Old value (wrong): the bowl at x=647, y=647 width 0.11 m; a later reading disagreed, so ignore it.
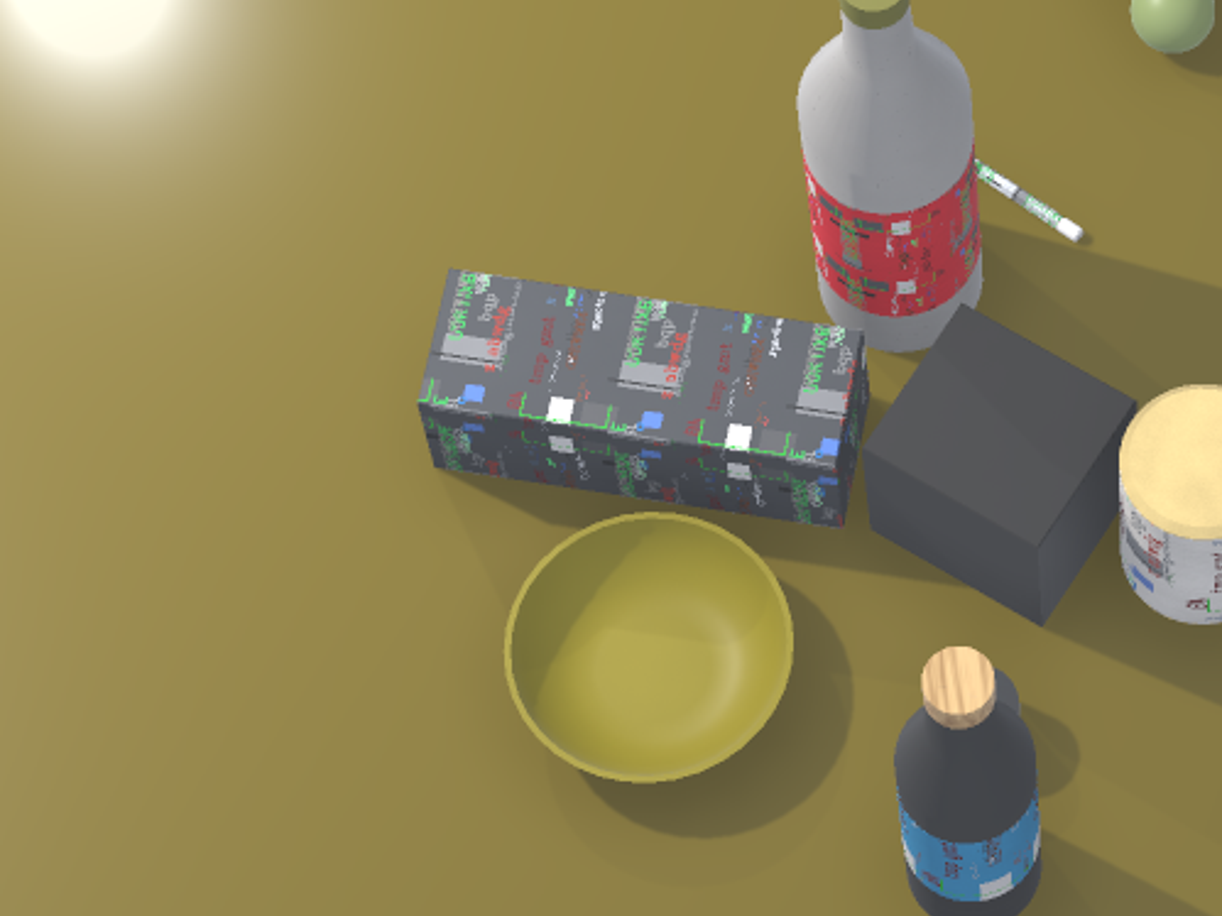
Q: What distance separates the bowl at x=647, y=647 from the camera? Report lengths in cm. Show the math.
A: Physical size ≈ 12.8 cm
Edges: (505, 647), (792, 647)
Size in pixels = 792 − 505 = 287 px
Focal length ≈ 6270 px
Distance = focal length × physical size ÷ size in pixels = 6270 × 12.8 ÷ 287 = 279.6 cm
